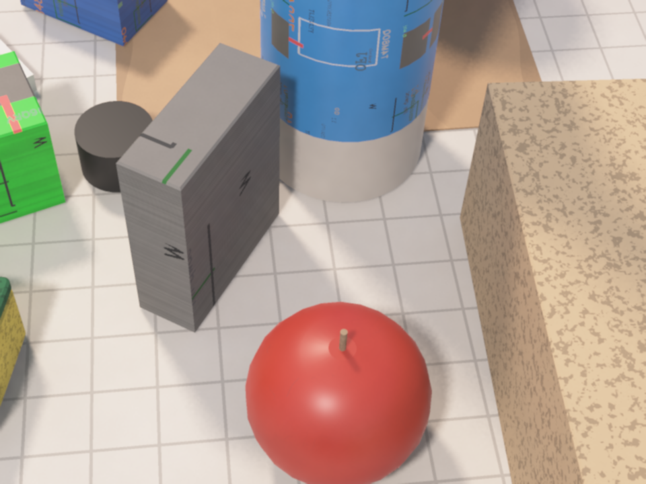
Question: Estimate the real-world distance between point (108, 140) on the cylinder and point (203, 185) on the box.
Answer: ~10.4 cm

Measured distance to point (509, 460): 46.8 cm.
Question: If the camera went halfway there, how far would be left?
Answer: That comes to 23.4 cm.

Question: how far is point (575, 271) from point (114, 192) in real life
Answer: Straight line: 24.5 cm.

